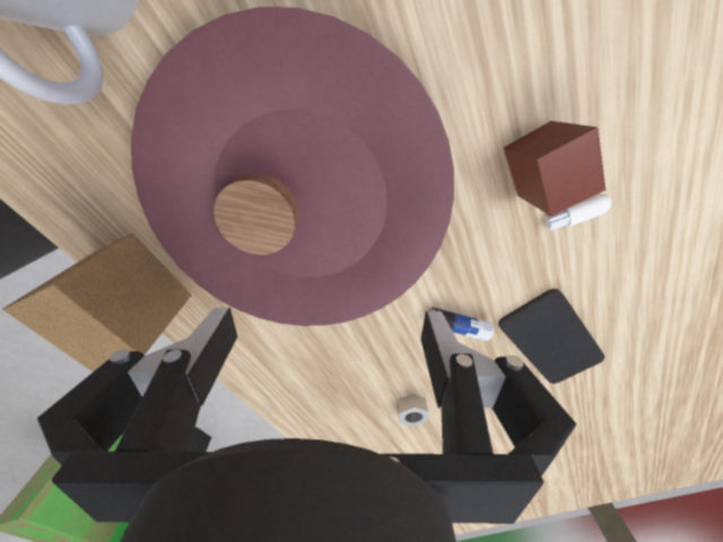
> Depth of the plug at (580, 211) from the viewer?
It's roughly 9.6 inches from the lens.
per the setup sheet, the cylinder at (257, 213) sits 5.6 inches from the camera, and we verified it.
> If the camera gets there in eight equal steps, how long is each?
That comes to 0.7 inches.
